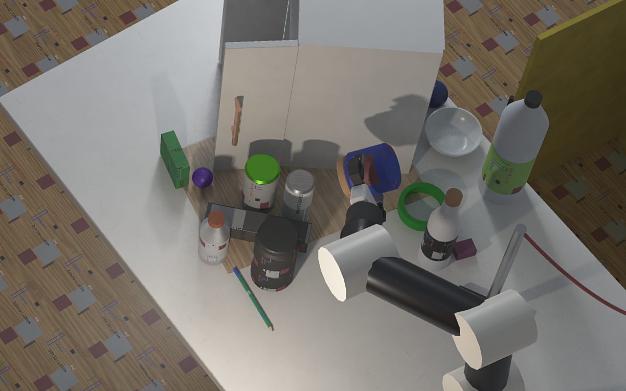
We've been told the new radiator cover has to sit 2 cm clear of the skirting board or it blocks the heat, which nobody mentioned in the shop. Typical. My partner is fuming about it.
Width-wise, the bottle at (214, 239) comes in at 5 cm.
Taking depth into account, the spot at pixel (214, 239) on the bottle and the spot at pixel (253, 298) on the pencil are 14 cm apart.
